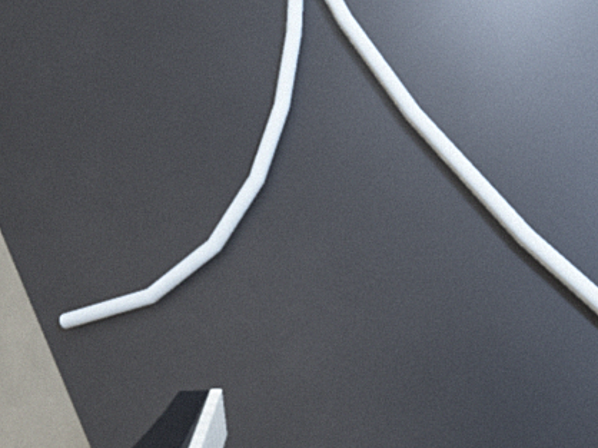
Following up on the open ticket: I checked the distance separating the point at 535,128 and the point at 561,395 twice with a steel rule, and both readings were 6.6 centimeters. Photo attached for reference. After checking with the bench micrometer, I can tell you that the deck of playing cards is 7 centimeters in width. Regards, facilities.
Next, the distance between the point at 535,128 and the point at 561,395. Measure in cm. 6.6 centimeters
